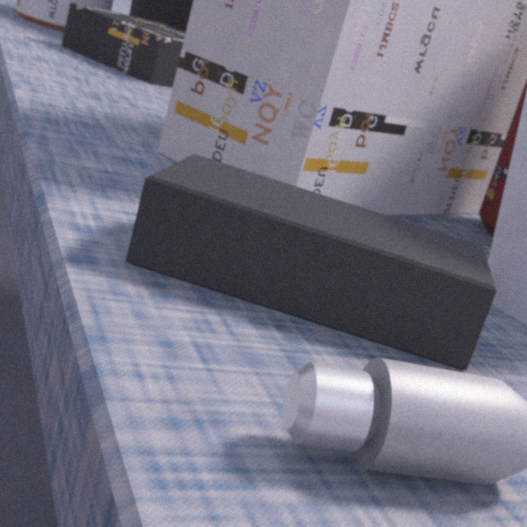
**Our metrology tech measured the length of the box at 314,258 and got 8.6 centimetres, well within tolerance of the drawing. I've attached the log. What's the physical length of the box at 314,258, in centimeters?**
8.6 centimetres.

